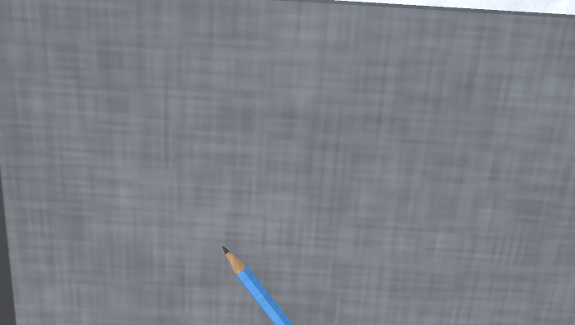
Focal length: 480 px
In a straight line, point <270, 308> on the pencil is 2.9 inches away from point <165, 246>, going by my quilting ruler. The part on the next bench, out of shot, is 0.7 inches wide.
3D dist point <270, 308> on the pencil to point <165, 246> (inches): 2.9
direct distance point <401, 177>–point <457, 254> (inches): 2.4
